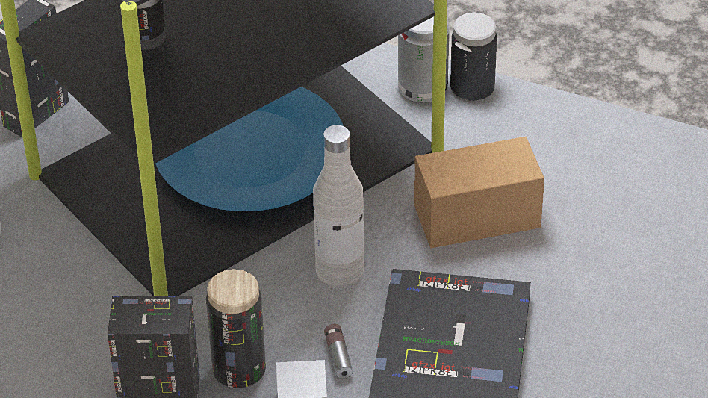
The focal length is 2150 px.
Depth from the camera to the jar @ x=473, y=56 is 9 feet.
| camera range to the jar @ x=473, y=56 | 9 feet |
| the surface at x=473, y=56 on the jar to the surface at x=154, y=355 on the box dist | 2 feet |
